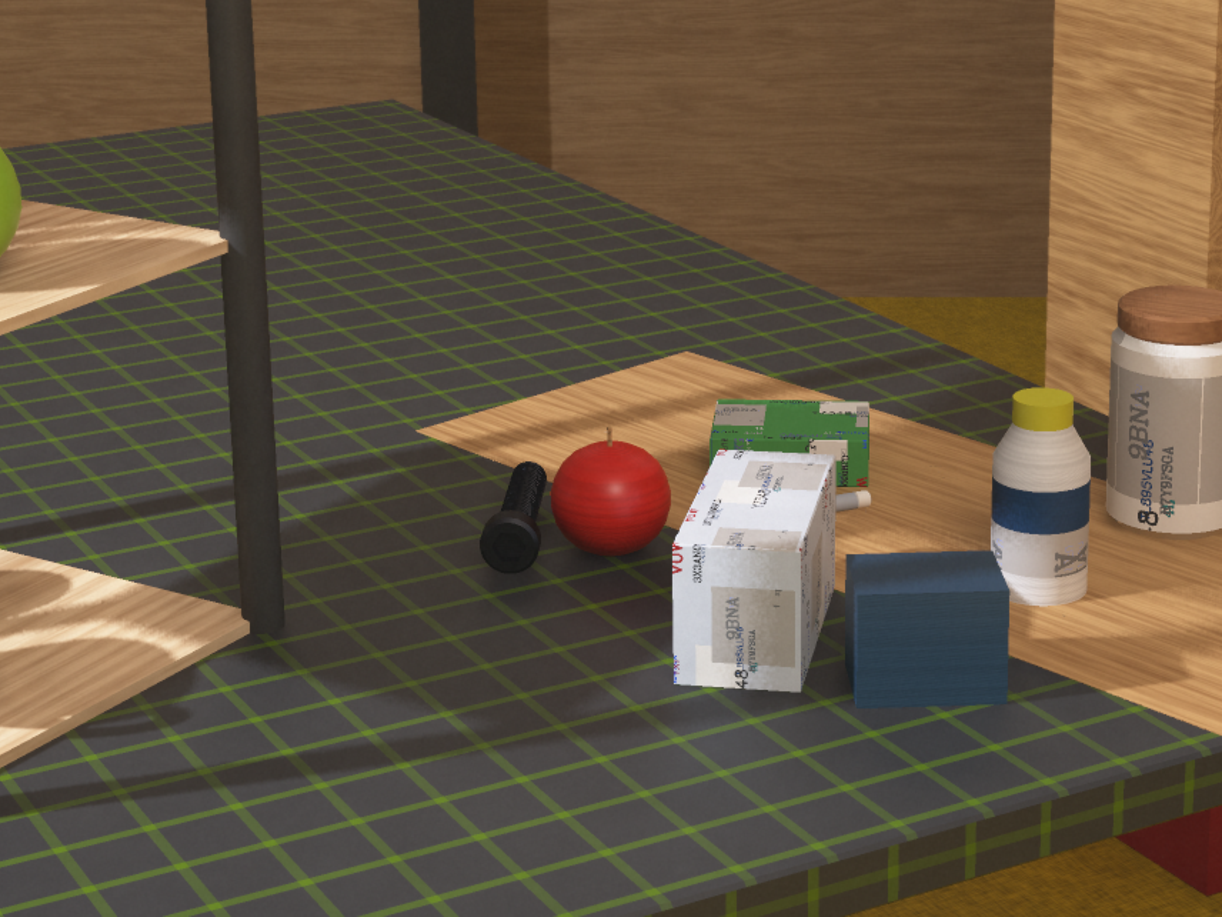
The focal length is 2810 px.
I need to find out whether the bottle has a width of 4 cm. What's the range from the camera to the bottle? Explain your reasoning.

Real span ≈ 4.7 cm
Opposite edges: (993, 495), (1088, 497)
Span in the image = √((1088 − 993)² + (497 − 495)²) = 95 px
Depth = focal length × real span ÷ span in the image = 2810 × 4.7 ÷ 95 = 139.0 cm
